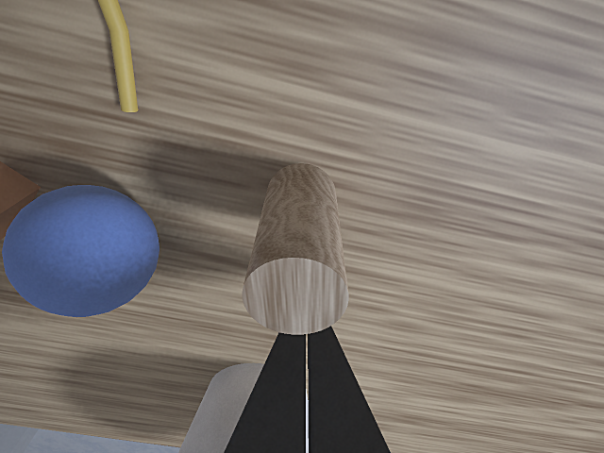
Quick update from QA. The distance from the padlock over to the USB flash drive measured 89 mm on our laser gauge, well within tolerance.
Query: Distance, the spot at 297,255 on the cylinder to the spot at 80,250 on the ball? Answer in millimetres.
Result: Approximately 63 mm.
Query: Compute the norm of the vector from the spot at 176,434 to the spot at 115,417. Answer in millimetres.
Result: Approximately 40 mm.
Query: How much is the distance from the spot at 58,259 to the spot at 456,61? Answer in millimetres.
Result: Approximately 124 mm.
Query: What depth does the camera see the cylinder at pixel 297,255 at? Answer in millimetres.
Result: Approximately 72 mm.
